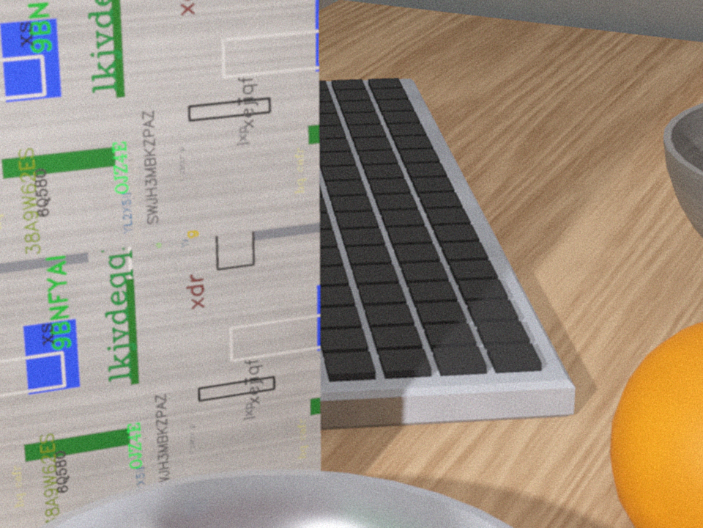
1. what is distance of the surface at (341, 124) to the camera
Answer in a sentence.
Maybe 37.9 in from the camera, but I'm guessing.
The surface at (341, 124) sits about 32.9 in away.
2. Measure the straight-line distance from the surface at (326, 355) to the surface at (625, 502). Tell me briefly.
Roughly 5.6 in in a straight line.
